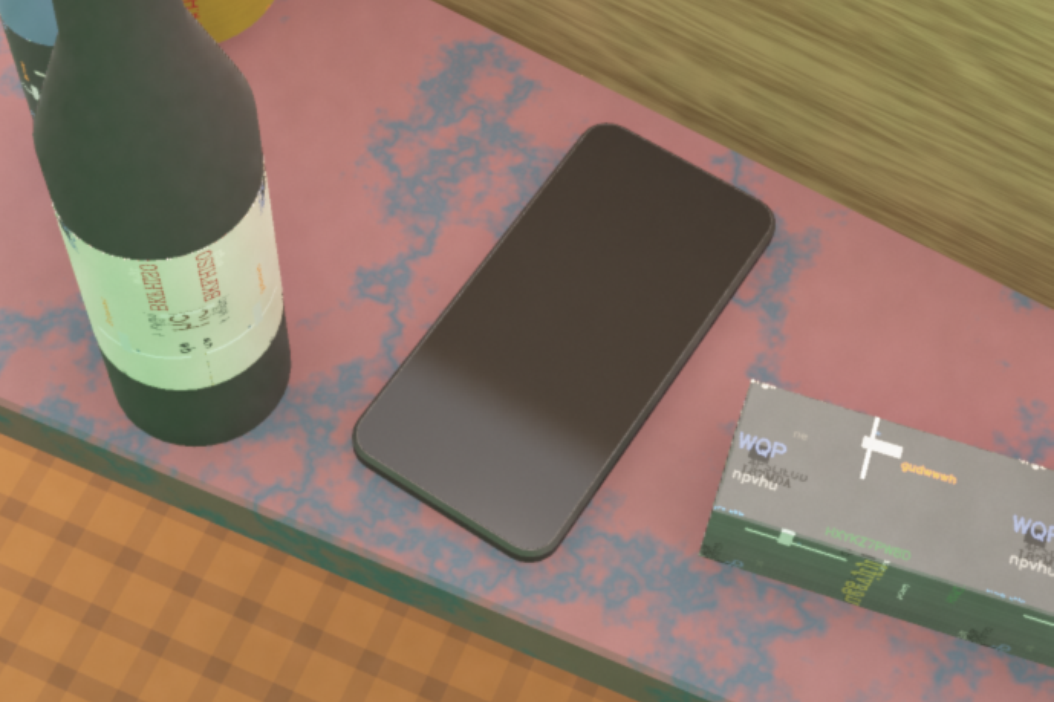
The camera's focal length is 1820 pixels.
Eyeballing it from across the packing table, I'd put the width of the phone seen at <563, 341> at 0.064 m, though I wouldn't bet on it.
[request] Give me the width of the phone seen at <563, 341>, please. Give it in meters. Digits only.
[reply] 0.077
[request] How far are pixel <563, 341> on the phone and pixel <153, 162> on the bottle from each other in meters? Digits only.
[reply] 0.186
